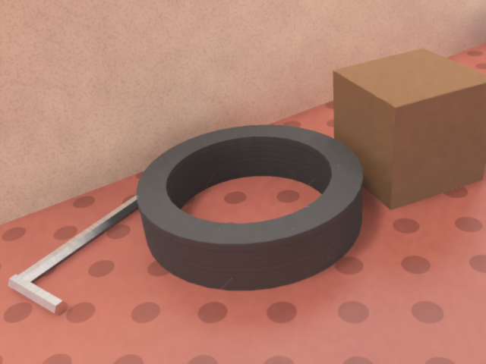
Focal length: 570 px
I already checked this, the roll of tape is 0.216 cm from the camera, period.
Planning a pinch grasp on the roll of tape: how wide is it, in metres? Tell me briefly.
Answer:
0.095 m, roughly.
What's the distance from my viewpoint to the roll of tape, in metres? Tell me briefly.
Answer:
It looks closer to 0.216 m, so I'd double-check that 0.216 cm.
